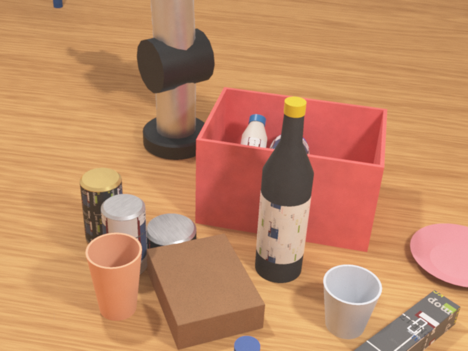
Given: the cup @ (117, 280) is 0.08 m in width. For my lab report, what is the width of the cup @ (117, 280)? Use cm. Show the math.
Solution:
True size = 8.0 cm, as given
Answer: 8.0 cm
